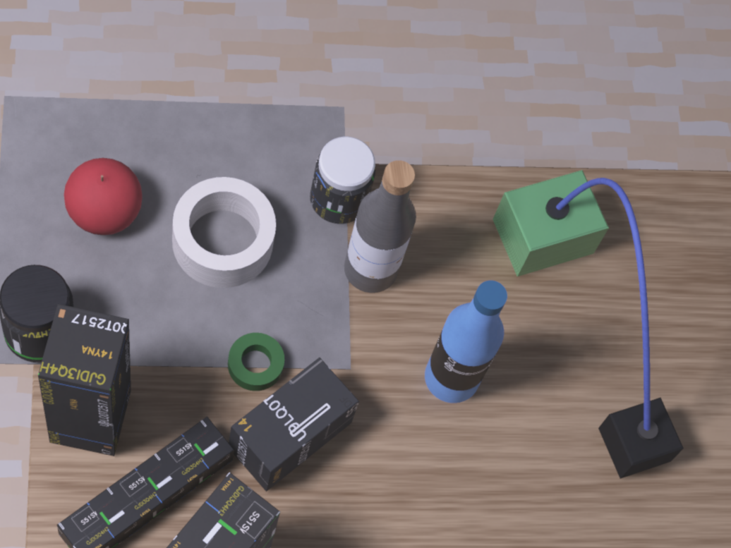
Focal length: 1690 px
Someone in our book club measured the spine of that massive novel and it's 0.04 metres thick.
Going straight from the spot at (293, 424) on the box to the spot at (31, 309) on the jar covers 0.29 metres.
